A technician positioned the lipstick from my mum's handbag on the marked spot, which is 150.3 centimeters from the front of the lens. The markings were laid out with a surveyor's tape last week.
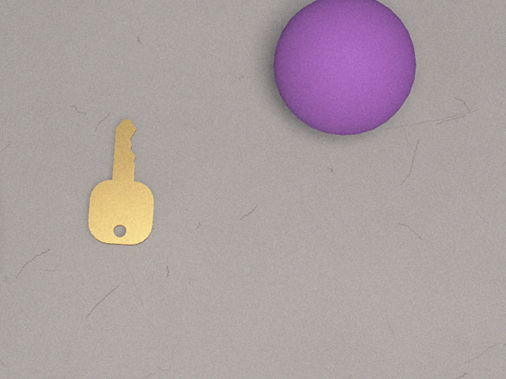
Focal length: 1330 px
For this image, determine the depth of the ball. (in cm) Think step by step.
Physical span ≈ 4.2 cm
Endpoints: (294, 114), (395, 14)
Span in pixels = √((395 − 294)² + (114 − 14)²) = 142 px
Distance from the camera = focal length × physical span / span in pixels = 1330 × 4.2 / 142 = 39.3 cm
